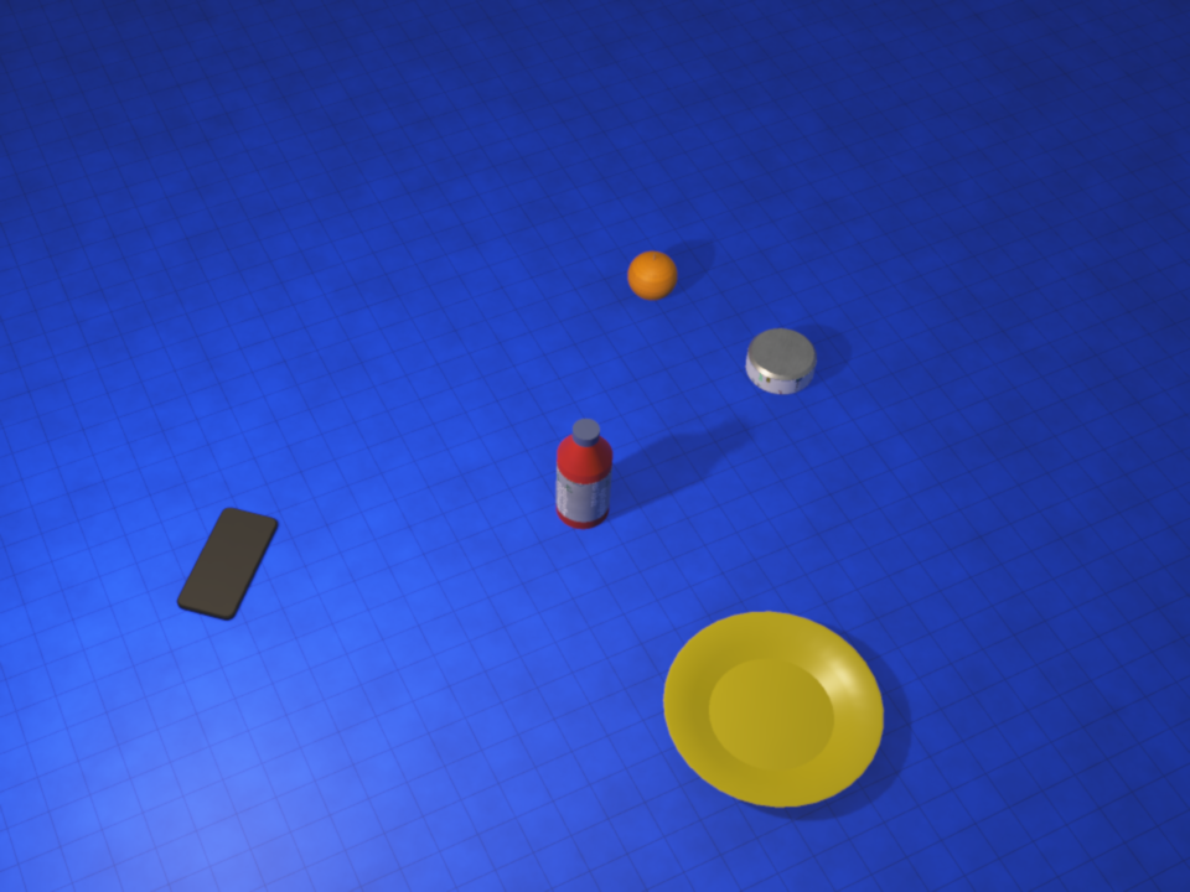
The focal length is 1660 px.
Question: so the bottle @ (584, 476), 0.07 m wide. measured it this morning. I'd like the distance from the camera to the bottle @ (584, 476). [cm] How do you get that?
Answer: Real span = 7.0 cm (as stated)
Opposite edges: (556, 473), (611, 474)
Apparent span = √((611 - 556)² + (474 - 473)²) = 55 px
Distance = focal length · real span / apparent span = 1660 · 7.0 / 55 = 211.3 cm
